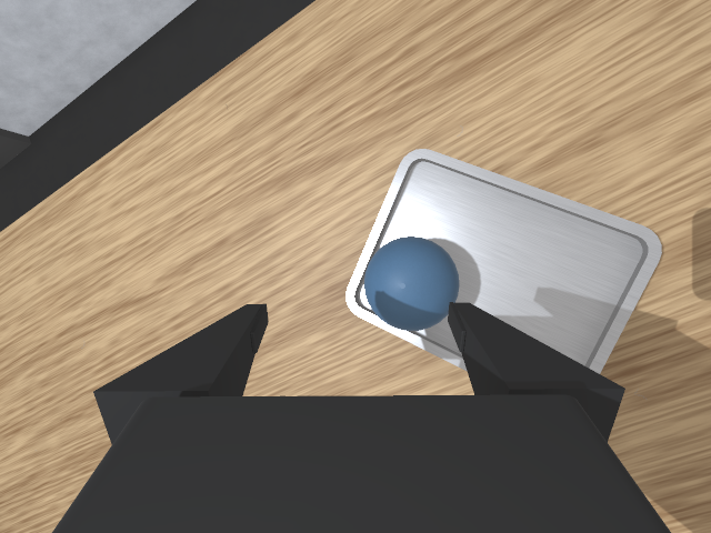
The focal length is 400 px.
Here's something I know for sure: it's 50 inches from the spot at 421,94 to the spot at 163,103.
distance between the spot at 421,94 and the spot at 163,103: 50 inches
